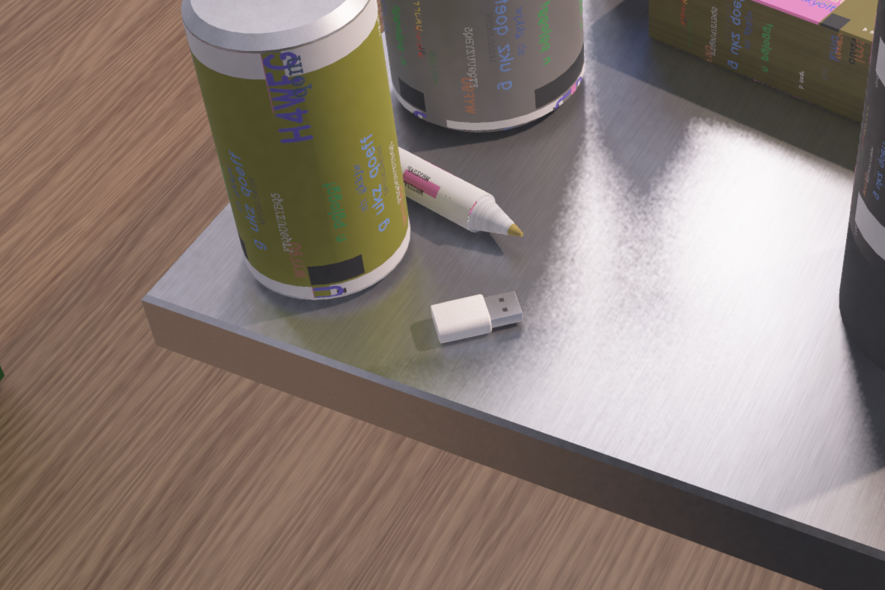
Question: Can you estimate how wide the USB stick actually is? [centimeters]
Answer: 1.5 cm

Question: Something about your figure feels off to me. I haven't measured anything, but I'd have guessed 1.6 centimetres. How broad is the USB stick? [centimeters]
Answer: 1.5 cm

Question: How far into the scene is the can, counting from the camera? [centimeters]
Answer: 49.4 cm

